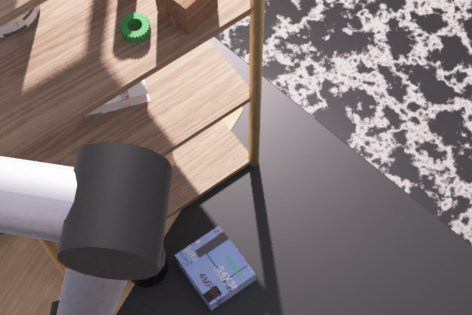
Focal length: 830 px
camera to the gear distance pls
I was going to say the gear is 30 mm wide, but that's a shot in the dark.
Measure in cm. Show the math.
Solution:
Real span ≈ 3.1 cm
Edge pixels: (120, 30), (149, 26)
Span in the image = √((149 - 120)² + (30 - 26)²) = 29 px
Distance from the camera = focal length · real span / span in the image = 830 · 3.1 / 29 = 88.7 cm
